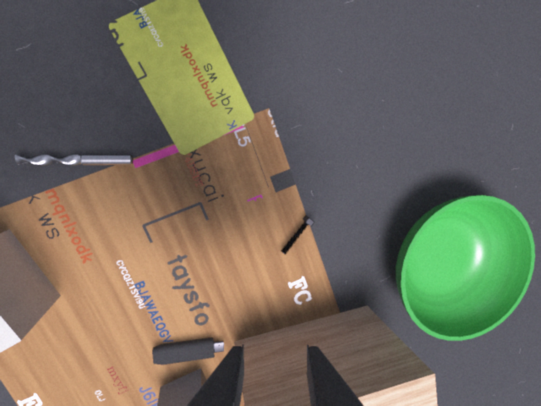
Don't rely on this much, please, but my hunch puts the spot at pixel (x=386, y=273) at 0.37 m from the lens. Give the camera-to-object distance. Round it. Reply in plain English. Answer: Looks like 0.27 m.
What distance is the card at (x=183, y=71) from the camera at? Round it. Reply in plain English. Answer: Roughly 0.21 m from the viewpoint.
